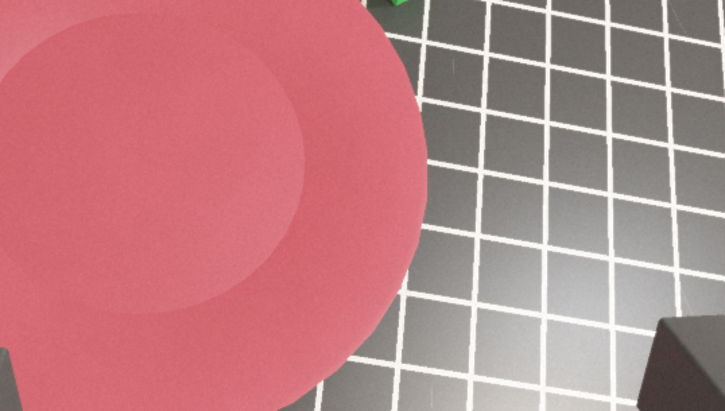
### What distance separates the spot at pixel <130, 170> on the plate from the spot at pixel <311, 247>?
8.1 cm or so.

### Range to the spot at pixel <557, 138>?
The spot at pixel <557, 138> sits about 36.2 cm away.

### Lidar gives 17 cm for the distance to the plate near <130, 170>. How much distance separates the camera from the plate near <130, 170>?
That's 17 cm.

